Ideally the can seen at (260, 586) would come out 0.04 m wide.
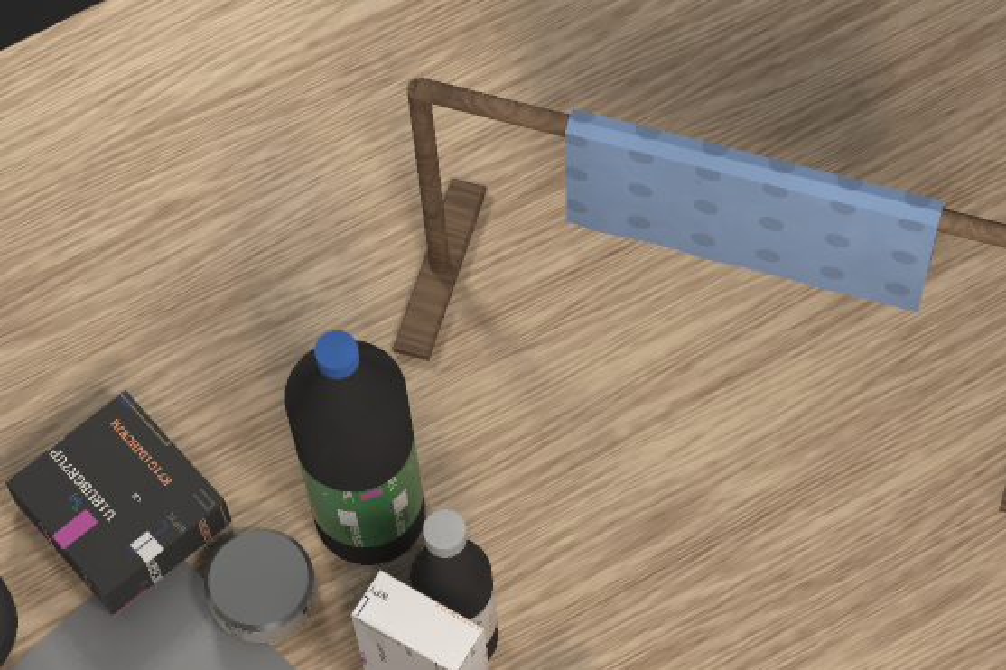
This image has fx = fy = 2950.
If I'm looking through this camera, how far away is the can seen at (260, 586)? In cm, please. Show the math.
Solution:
Actual size ~ 8.6 cm
Opposite edges: (204, 586), (316, 586)
Apparent size = 316 - 204 = 112 px
Distance = focal length * actual size / apparent size = 2950 * 8.6 / 112 = 226.5 cm
